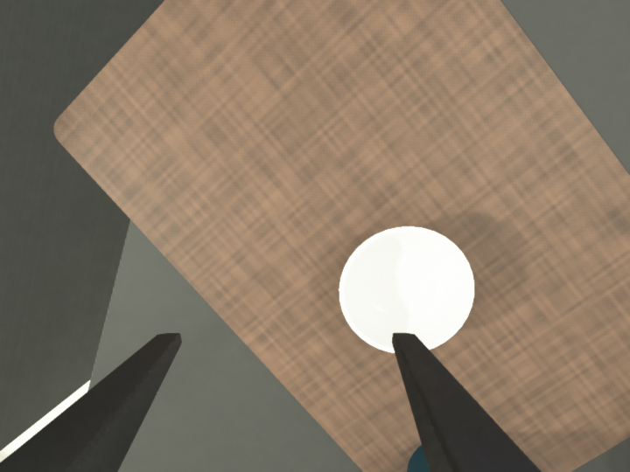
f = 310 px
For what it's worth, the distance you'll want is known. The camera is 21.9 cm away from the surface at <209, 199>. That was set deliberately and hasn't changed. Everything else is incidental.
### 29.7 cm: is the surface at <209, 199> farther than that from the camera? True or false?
false

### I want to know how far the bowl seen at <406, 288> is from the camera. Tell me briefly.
The depth is 21.6 cm.

